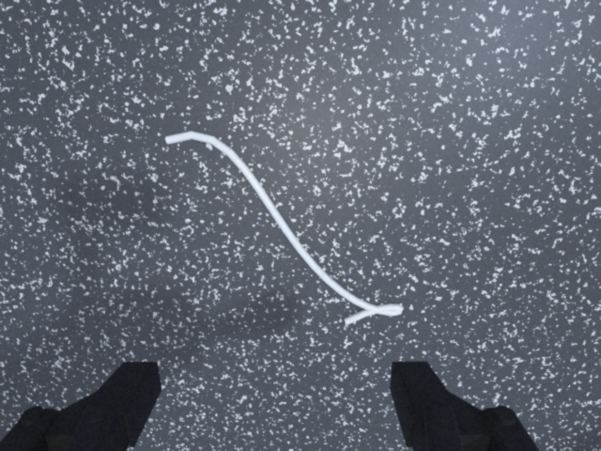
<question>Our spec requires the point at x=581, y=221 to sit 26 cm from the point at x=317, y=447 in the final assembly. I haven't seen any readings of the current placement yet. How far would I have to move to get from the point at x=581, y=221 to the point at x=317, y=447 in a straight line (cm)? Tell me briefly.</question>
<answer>Around 22 cm, point to point.</answer>
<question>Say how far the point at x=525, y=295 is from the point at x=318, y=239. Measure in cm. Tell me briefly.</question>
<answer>It's about 12 cm.</answer>
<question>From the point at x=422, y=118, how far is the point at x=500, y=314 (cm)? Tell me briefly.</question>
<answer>Straight line: 12 cm.</answer>
